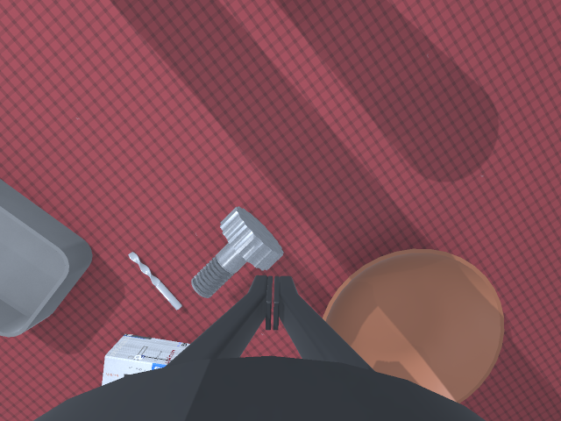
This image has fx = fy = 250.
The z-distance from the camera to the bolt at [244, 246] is 15.5 cm.
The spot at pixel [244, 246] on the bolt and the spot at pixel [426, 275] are 15.5 cm apart.
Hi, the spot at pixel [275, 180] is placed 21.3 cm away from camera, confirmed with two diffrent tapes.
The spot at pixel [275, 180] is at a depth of 21.3 cm.
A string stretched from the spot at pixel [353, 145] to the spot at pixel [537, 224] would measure 18.6 cm.
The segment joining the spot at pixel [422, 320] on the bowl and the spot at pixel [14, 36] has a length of 41.4 cm.
